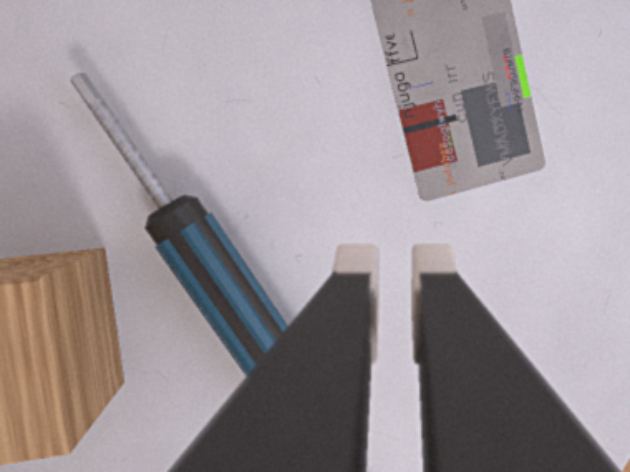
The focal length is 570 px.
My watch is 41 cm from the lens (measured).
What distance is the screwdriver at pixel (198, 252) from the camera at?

20 cm

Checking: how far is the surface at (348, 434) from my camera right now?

6.1 cm

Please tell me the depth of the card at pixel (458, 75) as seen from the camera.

21.5 cm

